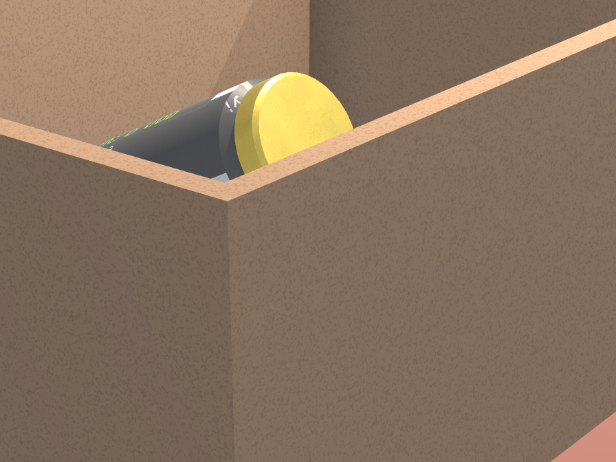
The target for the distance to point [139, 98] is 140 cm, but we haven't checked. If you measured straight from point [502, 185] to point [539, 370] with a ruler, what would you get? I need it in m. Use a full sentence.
In the real scene, point [502, 185] and point [539, 370] are separated by 0.1 metres, point to point.
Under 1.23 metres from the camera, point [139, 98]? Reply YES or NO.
NO
